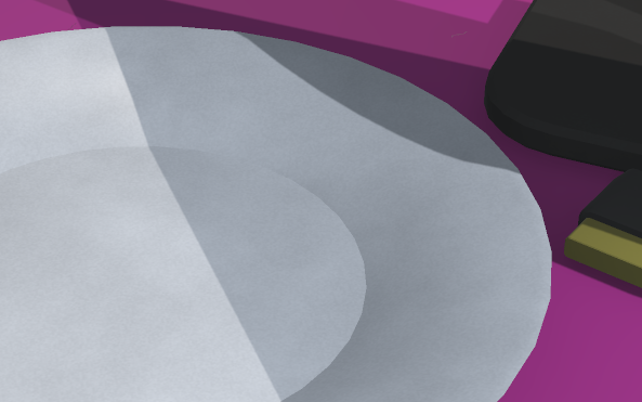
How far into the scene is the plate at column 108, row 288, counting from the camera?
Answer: 40 centimeters.
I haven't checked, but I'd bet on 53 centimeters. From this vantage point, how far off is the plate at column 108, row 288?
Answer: 40 centimeters.
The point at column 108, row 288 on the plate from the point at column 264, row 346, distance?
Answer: 4.3 centimeters.
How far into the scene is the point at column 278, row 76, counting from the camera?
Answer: 46.3 centimeters.
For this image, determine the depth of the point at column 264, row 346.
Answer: 38.4 centimeters.
